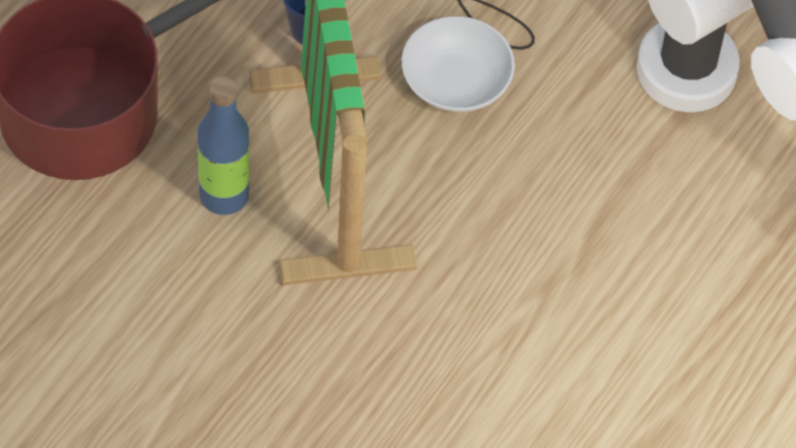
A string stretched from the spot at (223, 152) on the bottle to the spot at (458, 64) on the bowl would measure 0.38m.
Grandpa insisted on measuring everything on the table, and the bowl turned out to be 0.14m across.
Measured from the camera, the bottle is 3.45m away.
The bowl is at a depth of 3.69m.
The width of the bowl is 0.14m.
